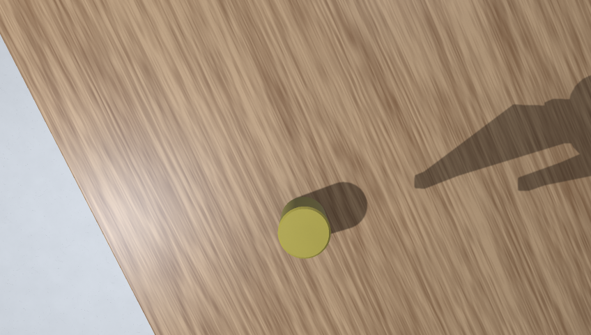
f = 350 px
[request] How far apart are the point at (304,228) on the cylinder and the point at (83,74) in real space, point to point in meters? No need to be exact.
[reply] 0.22 m
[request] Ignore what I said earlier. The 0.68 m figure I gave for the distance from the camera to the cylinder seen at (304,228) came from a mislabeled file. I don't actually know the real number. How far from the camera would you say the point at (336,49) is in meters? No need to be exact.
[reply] 0.28 m
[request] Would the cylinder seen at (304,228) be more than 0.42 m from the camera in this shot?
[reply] No
